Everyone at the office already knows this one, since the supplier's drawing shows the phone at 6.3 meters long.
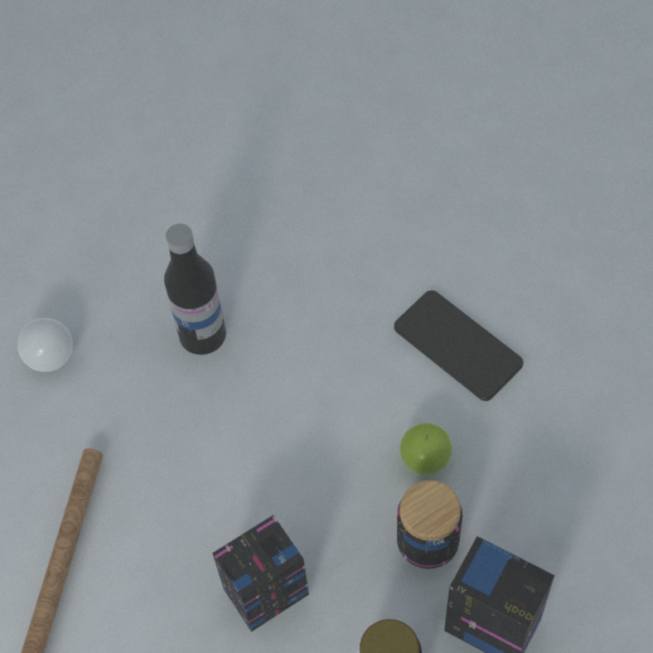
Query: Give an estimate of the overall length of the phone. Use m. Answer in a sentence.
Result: 6.3 meters can't be right. It looks like about 0.16 meters.
